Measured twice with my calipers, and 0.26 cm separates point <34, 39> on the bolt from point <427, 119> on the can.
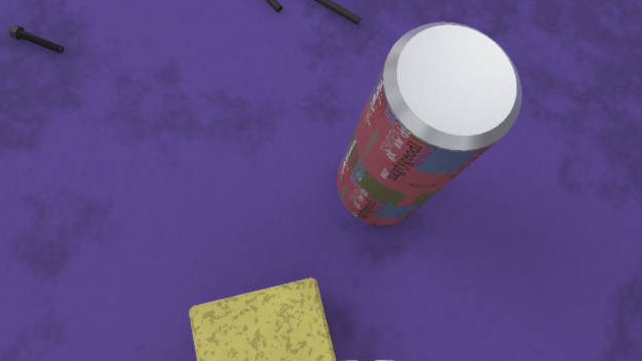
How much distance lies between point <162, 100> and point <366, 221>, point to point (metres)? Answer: Approximately 0.15 m.
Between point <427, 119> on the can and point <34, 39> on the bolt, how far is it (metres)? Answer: About 0.26 m, going by the photo. Is 0.26 cm a typo?
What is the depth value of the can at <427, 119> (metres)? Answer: Approximately 0.18 m.
